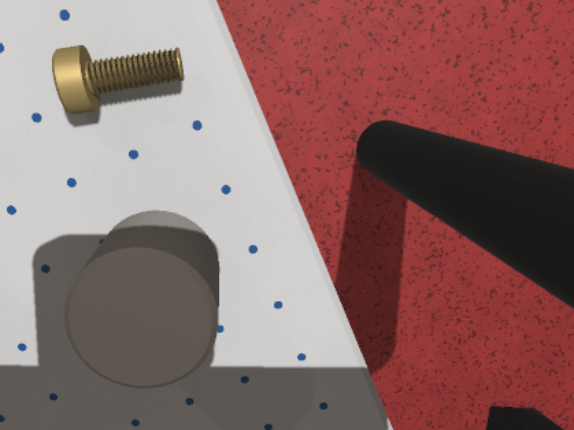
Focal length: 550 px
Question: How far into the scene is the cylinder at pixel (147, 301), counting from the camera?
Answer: 11.5 centimeters.

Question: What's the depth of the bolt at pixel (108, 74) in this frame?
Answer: 12.7 centimeters.

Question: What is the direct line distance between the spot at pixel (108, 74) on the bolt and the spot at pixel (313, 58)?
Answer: 78.2 centimeters.

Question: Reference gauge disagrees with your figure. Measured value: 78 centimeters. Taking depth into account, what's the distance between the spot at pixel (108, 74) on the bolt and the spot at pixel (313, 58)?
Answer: 78 centimeters.

